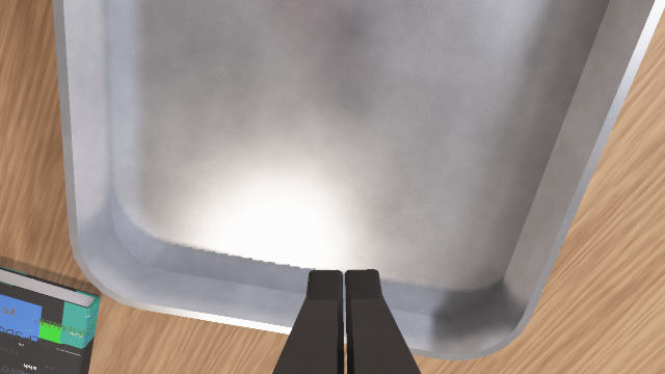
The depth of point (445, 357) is 268 millimetres.
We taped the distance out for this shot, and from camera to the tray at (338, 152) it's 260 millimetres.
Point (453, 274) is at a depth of 289 millimetres.
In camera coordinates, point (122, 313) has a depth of 317 millimetres.
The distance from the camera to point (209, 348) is 326 millimetres.
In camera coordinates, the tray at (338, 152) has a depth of 260 millimetres.
